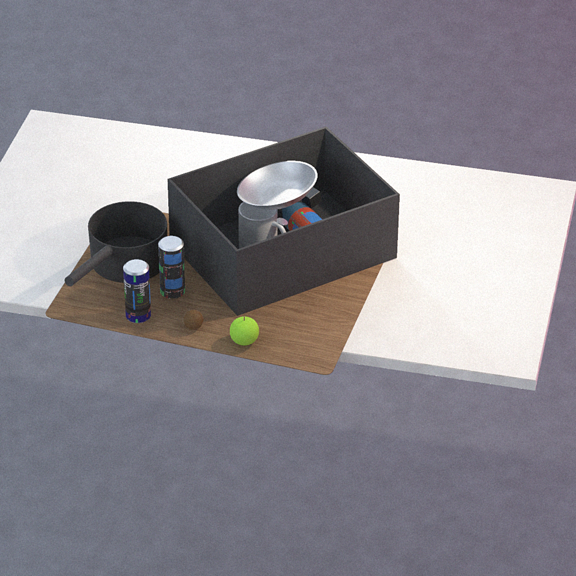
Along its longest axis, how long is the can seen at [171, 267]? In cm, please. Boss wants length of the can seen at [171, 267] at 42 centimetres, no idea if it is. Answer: 14 centimetres
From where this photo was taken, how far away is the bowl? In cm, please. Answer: 477 centimetres
